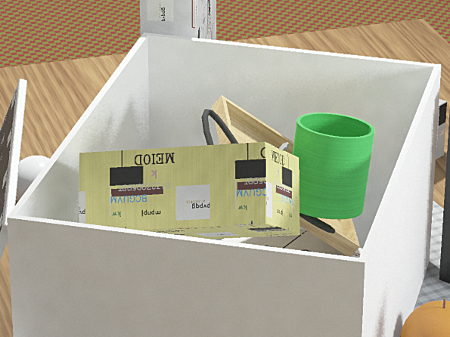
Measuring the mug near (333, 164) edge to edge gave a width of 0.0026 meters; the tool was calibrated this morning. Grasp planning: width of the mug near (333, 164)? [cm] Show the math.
0.0026 meters can't be right, so I'll go by the picture.
Distance from the camera: about 175.6 cm
Edge pixels: (299, 161), (368, 171)
Span in pixels = sqrt((368 - 299)^2 + (171 - 161)^2) = 70 px
Focal length: about 1980 px
Physical span = distance from the camera * span in pixels / focal length = 175.6 * 70 / 1980 = 6.2 cm
